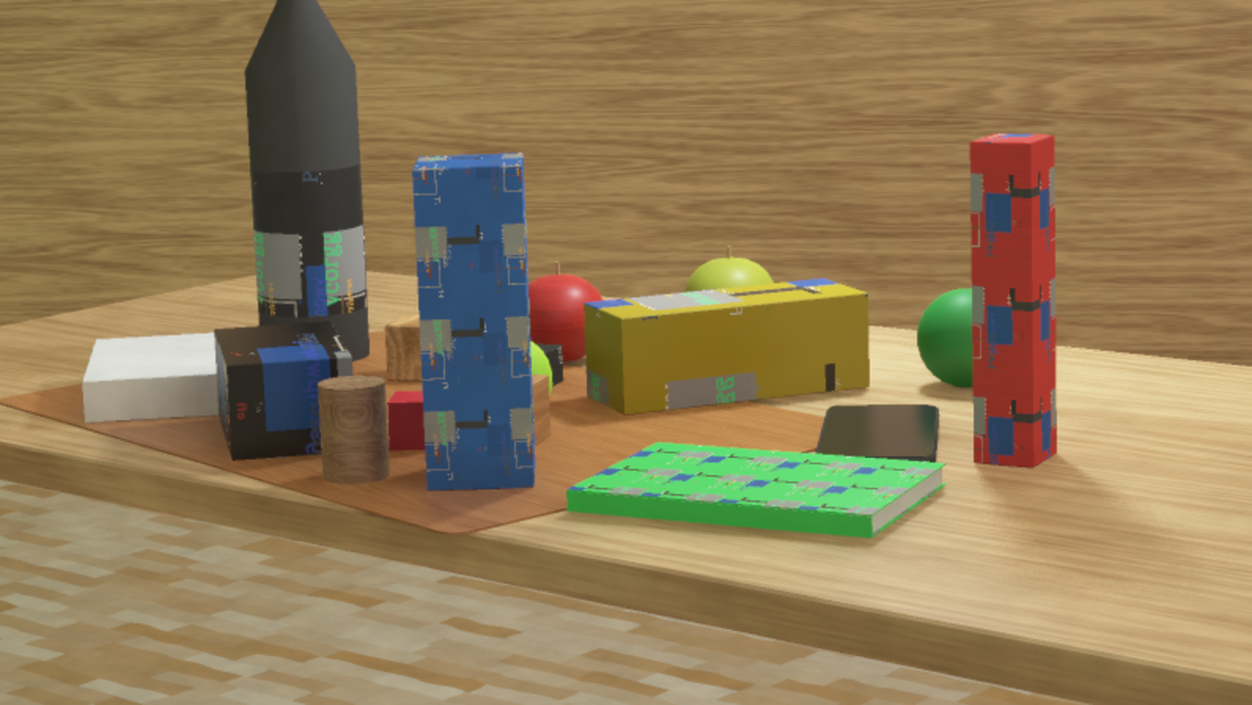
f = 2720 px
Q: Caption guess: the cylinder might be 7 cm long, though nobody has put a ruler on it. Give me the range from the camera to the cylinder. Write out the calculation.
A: Real size ≈ 6.9 cm
Opposite edges: (351, 376), (356, 483)
Apparent size = √((356 − 351)² + (483 − 376)²) = 107 px
Distance = focal length × real size ÷ apparent size = 2720 × 6.9 ÷ 107 = 175.4 cm
